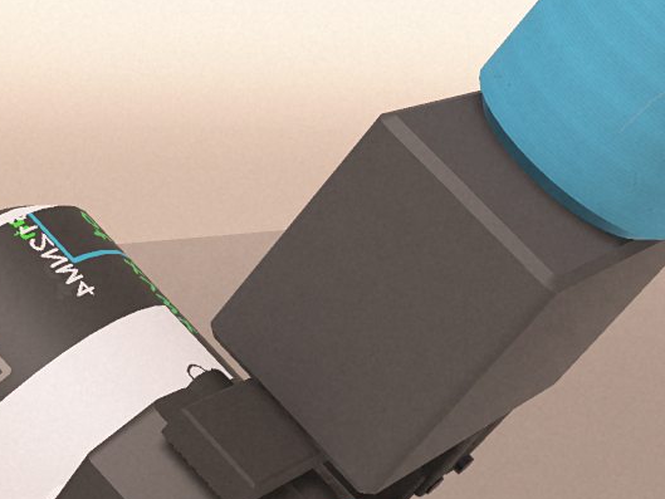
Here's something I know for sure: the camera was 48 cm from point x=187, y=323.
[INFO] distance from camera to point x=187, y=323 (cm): 48
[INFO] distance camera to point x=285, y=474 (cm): 38.4
